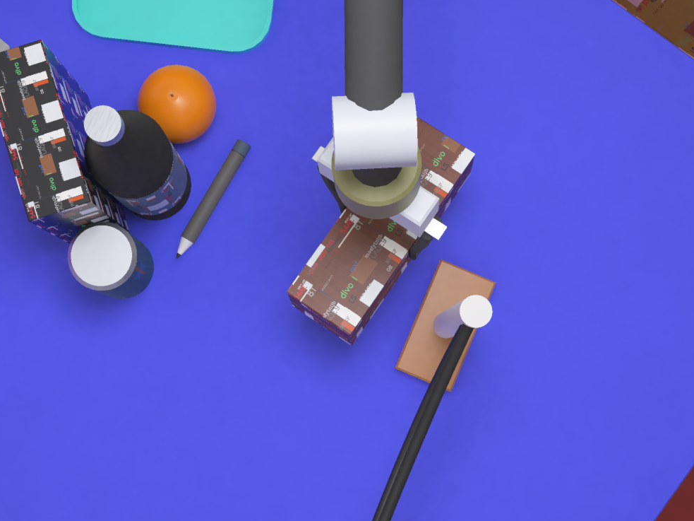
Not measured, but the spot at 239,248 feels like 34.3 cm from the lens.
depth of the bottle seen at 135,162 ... 103.4 cm
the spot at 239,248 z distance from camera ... 125.1 cm
